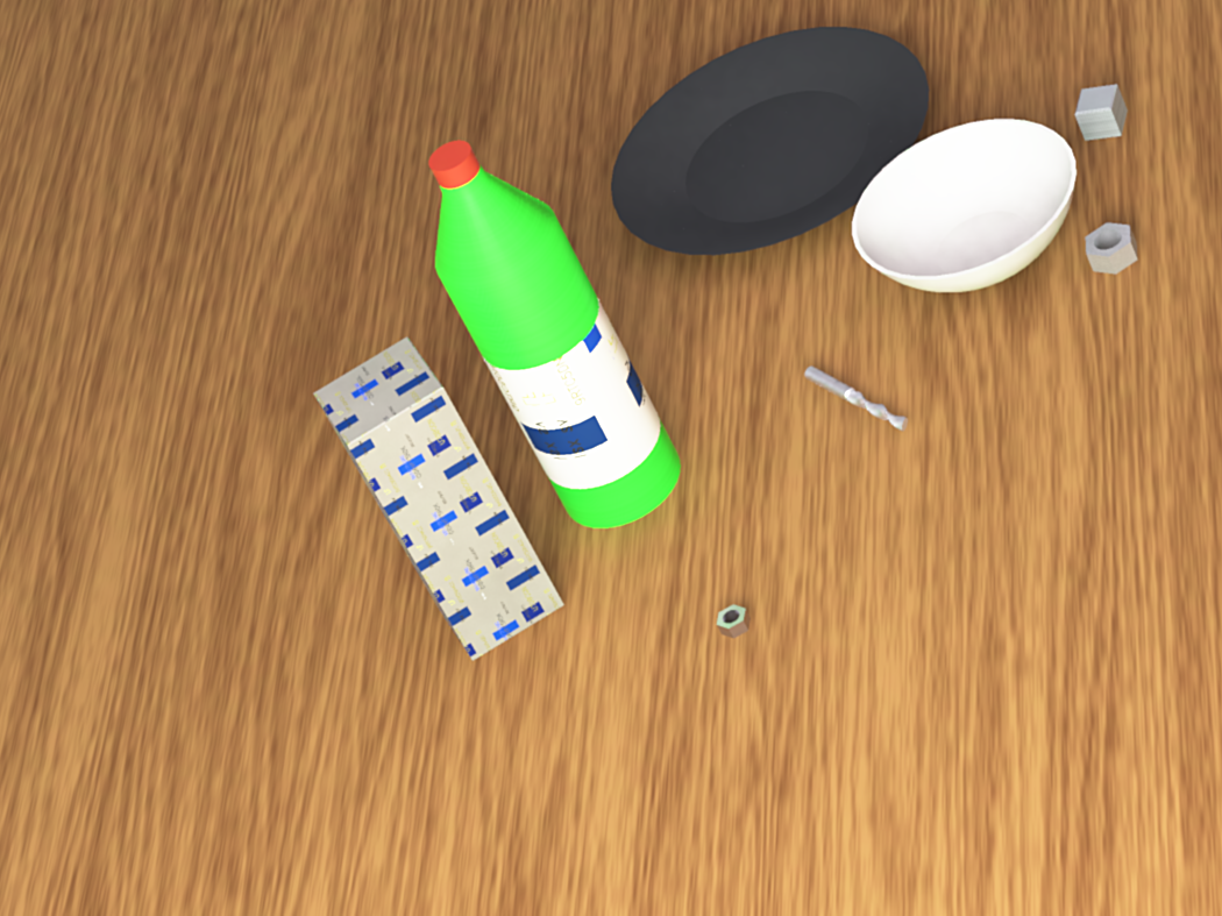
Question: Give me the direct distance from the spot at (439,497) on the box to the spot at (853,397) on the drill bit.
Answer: 0.31 m

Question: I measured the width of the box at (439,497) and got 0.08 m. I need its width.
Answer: 0.08 m

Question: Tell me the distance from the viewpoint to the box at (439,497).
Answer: 3.04 m

